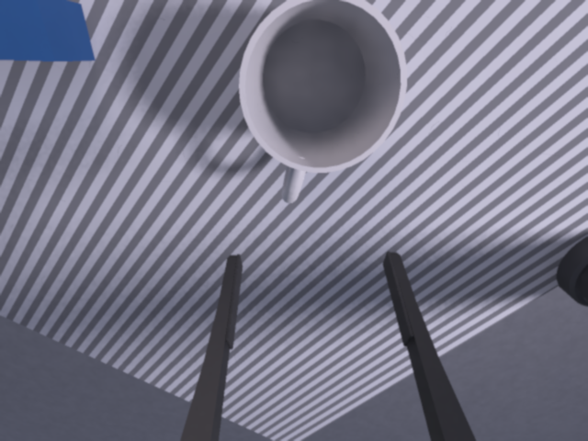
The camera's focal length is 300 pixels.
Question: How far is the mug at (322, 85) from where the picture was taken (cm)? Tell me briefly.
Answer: The mug at (322, 85) has a depth from the camera of 23cm.

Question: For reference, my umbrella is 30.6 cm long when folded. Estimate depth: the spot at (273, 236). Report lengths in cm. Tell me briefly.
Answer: The spot at (273, 236) is at a depth of 29.8cm.

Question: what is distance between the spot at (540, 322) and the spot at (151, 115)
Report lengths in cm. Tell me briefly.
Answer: The vector from the spot at (540, 322) to the spot at (151, 115) has a length of 203.9cm.

